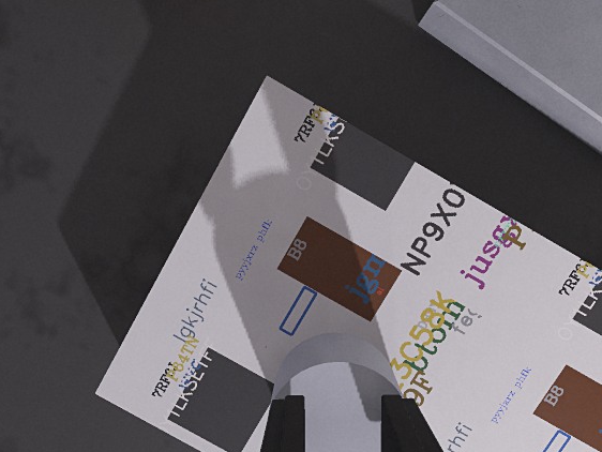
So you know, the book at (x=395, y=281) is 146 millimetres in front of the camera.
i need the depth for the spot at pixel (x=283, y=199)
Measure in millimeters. 144 millimetres
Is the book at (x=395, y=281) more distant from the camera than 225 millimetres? no
